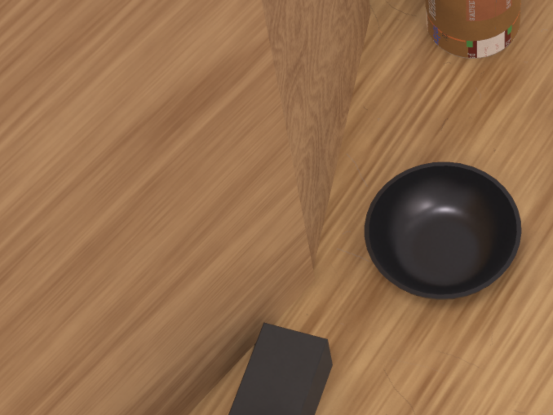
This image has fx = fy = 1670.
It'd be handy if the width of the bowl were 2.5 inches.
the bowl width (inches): 3.9
